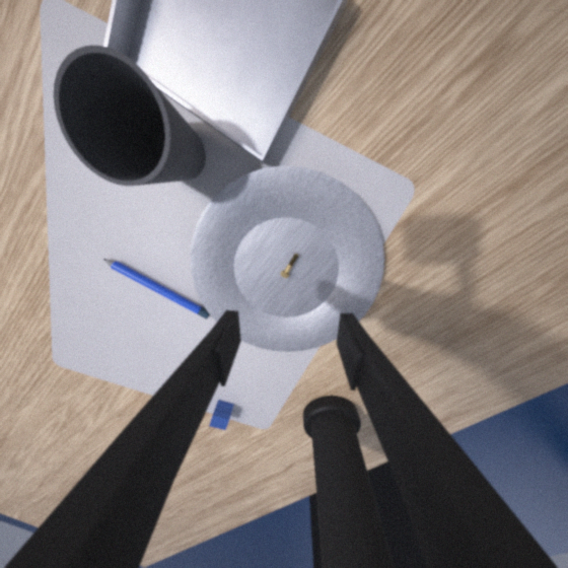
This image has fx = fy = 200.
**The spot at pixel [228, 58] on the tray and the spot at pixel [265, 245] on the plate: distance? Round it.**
0.16 m

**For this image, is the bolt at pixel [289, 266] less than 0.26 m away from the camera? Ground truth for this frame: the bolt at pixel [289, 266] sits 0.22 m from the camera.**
yes

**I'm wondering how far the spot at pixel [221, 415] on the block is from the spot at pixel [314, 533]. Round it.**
1.71 m

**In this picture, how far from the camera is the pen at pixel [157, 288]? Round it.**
0.24 m

